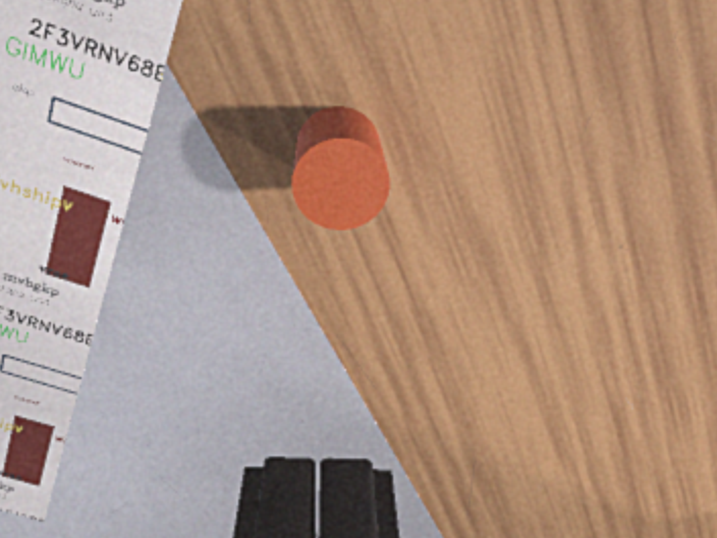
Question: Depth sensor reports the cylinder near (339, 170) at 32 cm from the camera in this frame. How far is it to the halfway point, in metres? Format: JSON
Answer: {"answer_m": 0.16}

